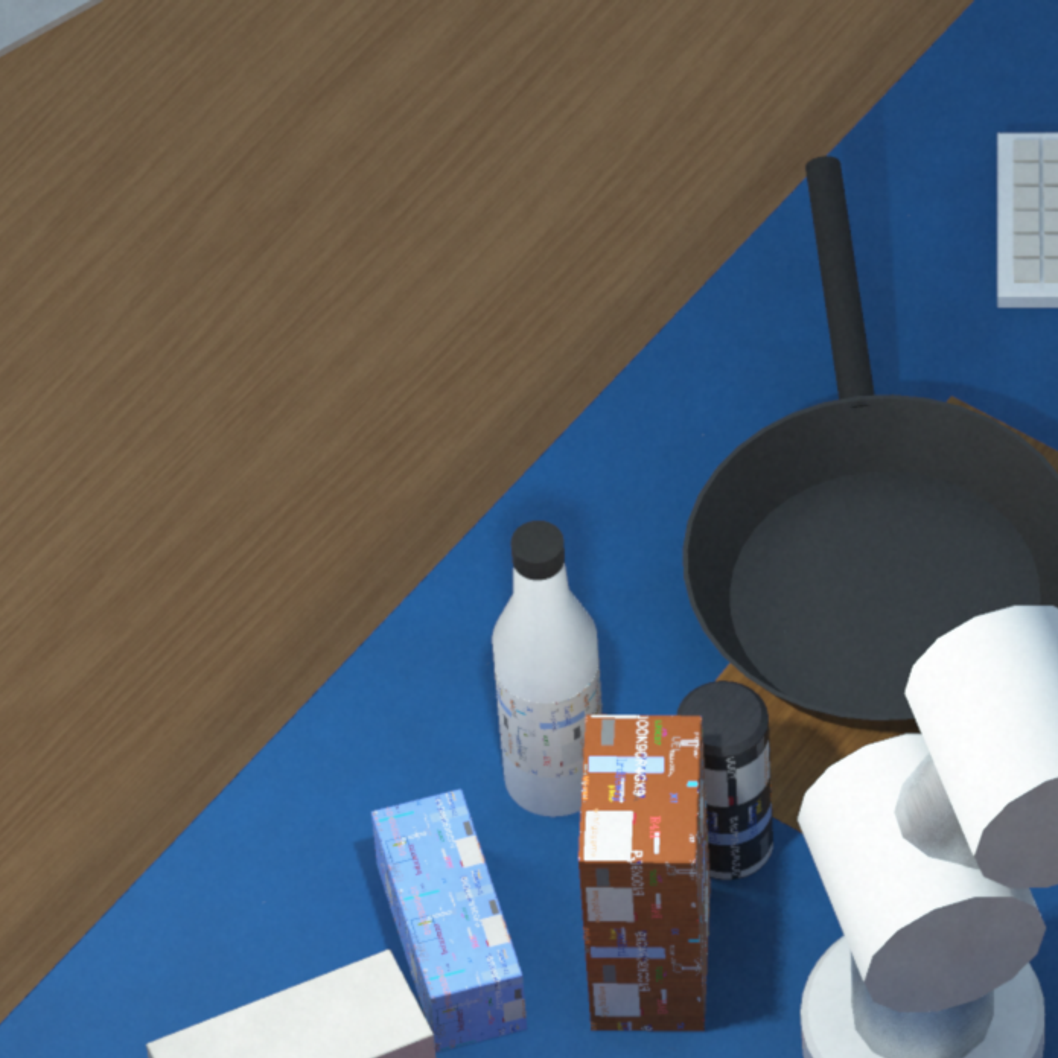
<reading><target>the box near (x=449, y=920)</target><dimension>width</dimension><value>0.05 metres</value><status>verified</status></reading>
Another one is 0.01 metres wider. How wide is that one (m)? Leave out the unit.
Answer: 0.06
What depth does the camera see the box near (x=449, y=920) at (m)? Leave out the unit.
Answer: 3.73
